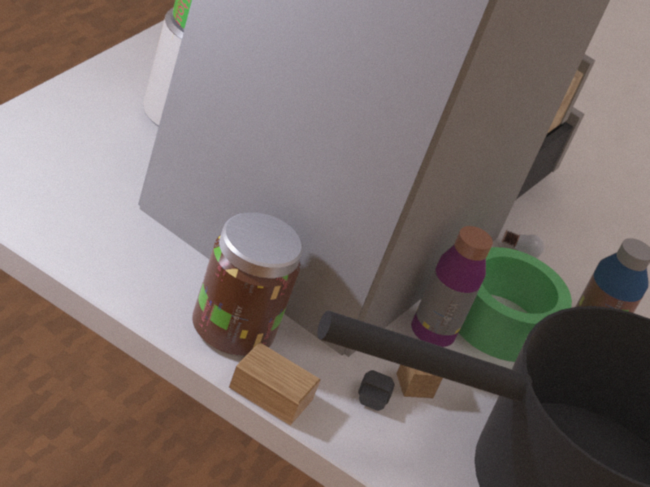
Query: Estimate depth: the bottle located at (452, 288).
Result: about 120.8 cm
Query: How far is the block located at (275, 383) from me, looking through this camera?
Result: about 111.4 cm
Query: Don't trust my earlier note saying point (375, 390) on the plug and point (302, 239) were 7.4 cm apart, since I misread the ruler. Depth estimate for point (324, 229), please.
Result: about 116 cm
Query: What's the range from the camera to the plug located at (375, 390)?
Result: about 116.1 cm
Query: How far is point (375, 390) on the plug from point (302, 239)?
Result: about 13.9 cm
